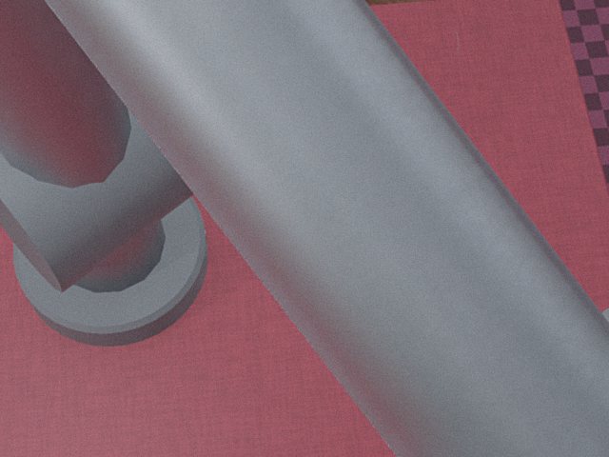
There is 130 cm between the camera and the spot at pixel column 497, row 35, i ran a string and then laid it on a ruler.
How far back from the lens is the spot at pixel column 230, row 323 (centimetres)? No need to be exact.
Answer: 114 cm
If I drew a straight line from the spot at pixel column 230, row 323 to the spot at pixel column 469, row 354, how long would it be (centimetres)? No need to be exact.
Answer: 70 cm
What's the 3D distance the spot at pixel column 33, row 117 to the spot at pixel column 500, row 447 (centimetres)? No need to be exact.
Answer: 51 cm
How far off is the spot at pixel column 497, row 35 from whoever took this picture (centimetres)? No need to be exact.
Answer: 130 cm
